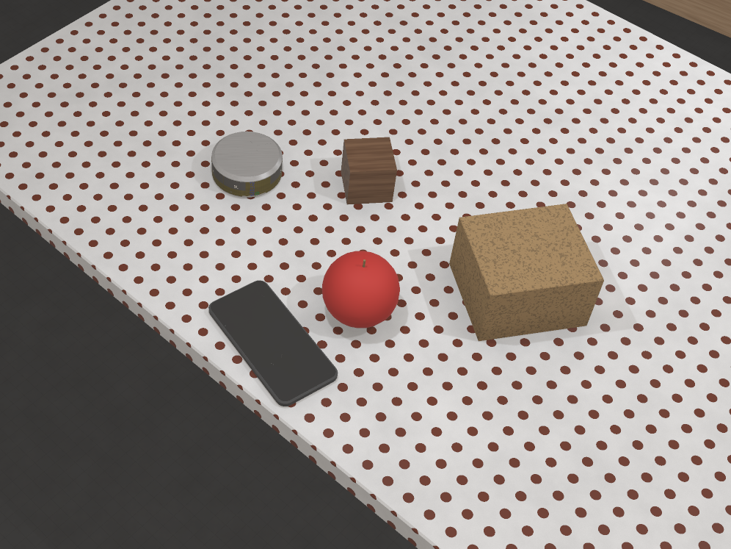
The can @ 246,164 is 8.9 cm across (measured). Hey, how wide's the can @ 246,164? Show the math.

Physical span = 8.9 cm (your figure)
So the width is 8.9 cm.
